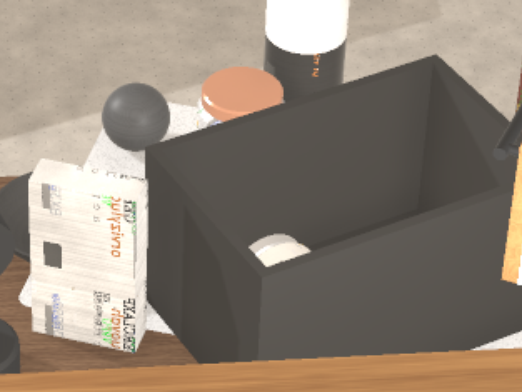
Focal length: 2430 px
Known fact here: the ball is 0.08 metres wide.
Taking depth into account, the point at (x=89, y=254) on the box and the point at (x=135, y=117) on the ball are 0.34 metres apart.
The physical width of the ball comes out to 0.08 metres.
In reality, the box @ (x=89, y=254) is 0.13 metres wide.
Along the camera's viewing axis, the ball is 2.9 metres out.
